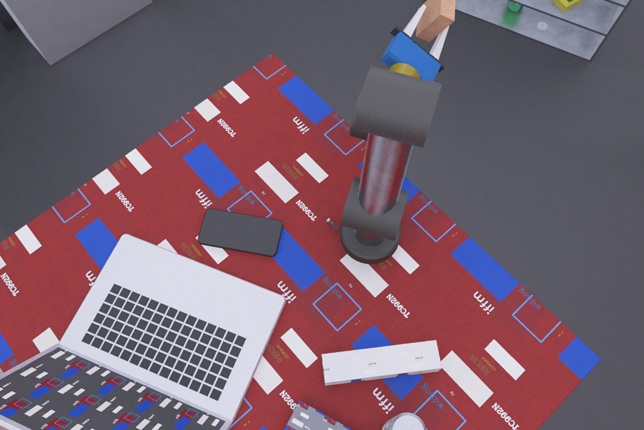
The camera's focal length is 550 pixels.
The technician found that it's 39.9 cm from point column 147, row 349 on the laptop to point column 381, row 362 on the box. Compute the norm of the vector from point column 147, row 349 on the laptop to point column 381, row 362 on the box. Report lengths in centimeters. 39.9 cm
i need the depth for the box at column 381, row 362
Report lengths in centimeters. 90.9 cm
